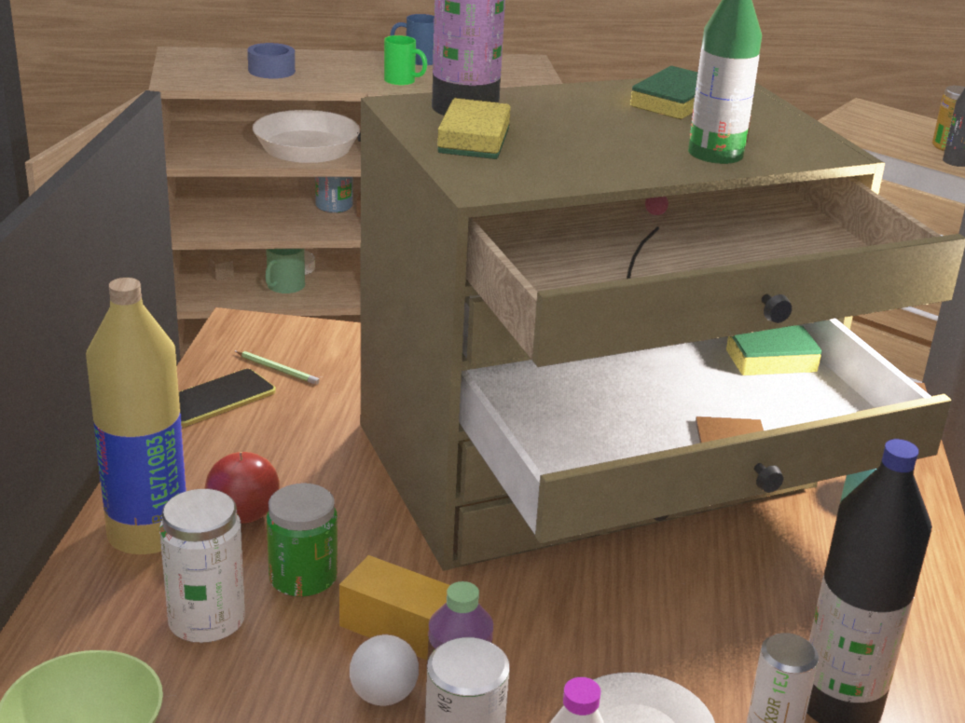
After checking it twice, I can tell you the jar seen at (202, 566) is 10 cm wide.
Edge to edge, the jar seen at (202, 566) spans 10 cm.
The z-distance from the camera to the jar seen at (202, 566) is 176 cm.
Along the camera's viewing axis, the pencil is 245 cm out.
